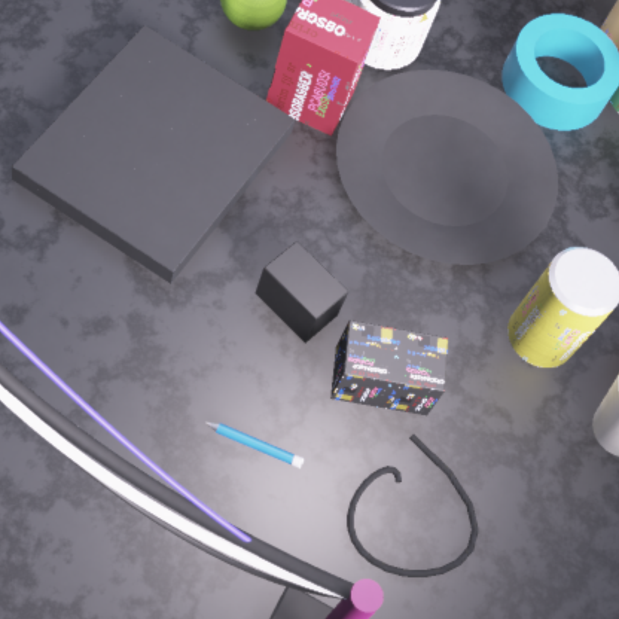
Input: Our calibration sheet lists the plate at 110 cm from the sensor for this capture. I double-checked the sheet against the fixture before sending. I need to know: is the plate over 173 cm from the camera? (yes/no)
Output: No
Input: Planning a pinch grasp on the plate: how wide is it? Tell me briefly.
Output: For the plate, the width is 19.1 cm.
